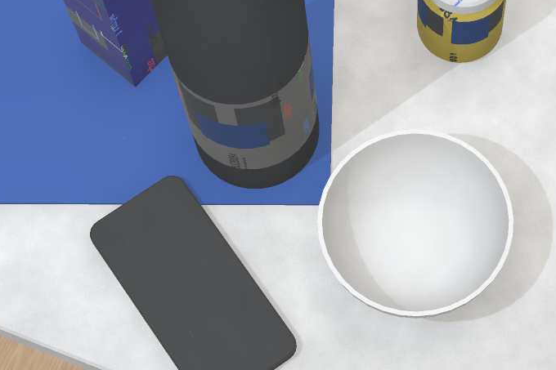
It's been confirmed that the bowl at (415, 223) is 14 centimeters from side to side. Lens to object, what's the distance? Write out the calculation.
Physical size ≈ 14.0 cm (from the question)
Edge pixels: (347, 290), (483, 155)
Size in the image = √((483 − 347)² + (290 − 155)²) = 192 px
Focal length ≈ 1690 px
Depth = focal length × physical size ÷ size in the image = 1690 × 14.0 ÷ 192 = 123.2 cm
